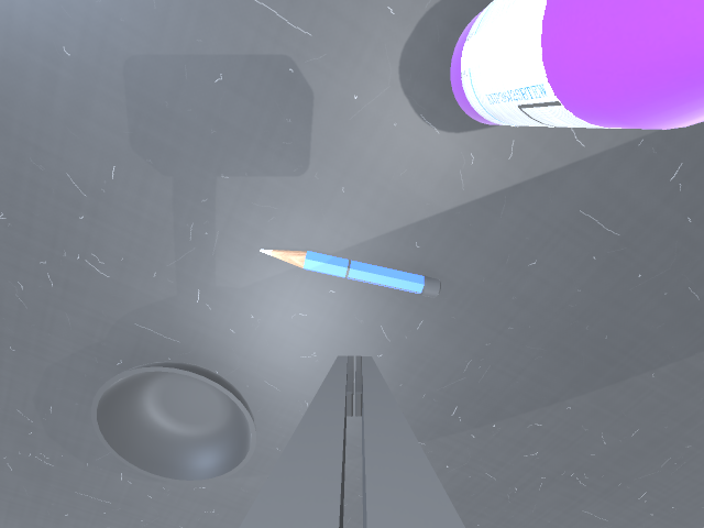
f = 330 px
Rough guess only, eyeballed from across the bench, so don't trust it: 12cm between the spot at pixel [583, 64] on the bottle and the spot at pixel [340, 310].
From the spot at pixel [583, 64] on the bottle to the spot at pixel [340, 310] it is 14.7cm.
